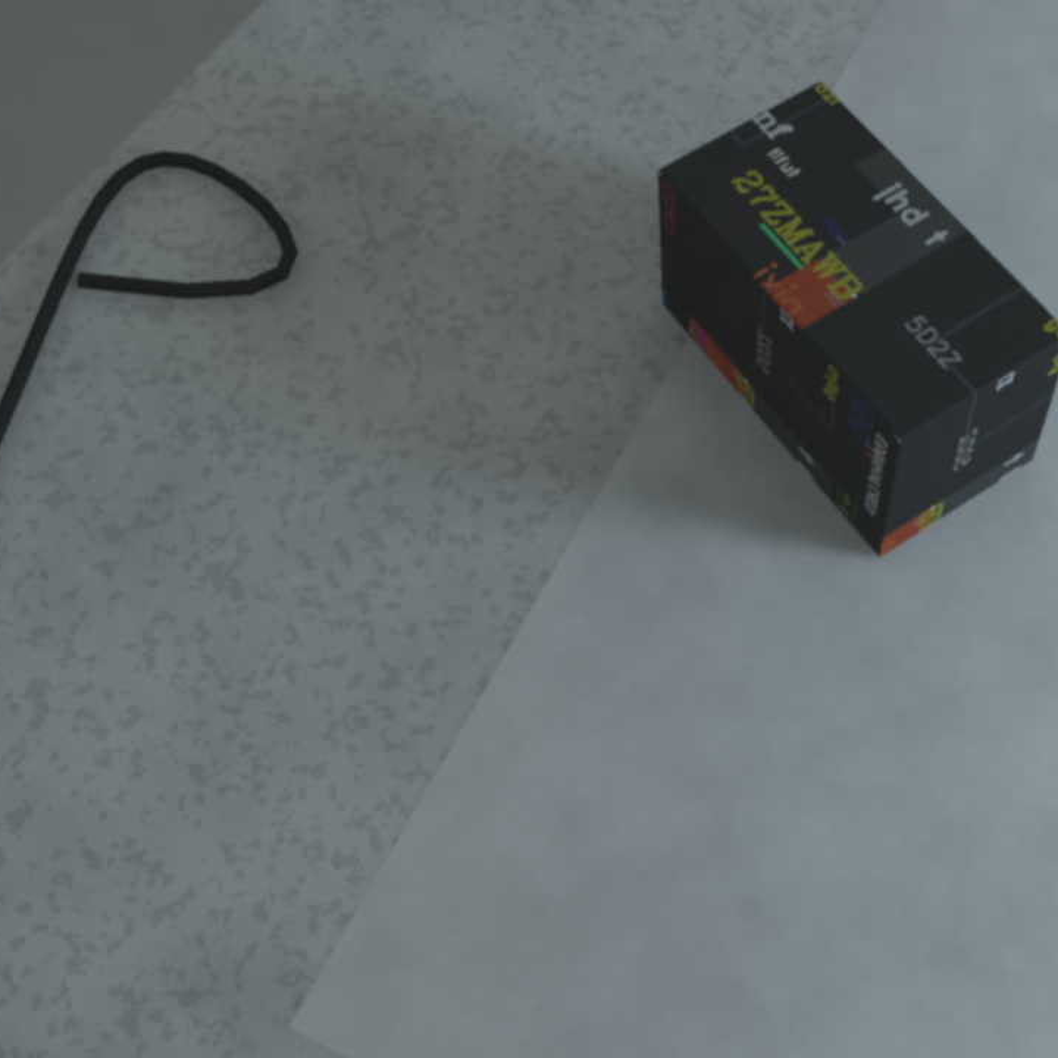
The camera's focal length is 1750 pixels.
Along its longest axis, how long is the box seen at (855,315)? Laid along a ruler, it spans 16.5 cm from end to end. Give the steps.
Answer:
Actual size ~ 16.5 cm (from the question)
There's nothing to calculate: the length is 16.5 cm.
